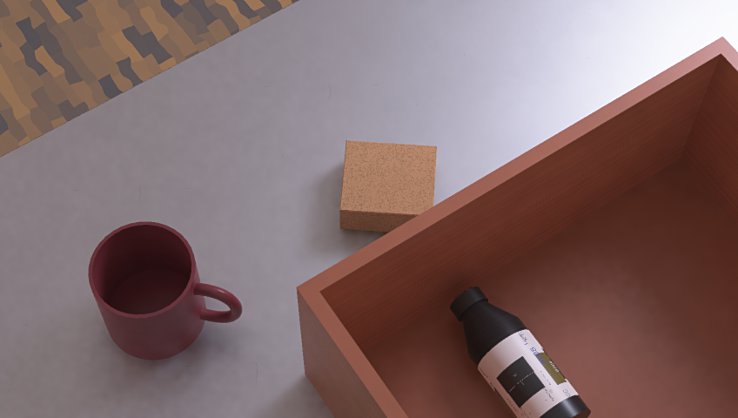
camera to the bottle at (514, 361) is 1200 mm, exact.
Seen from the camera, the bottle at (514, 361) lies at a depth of 1200 mm.
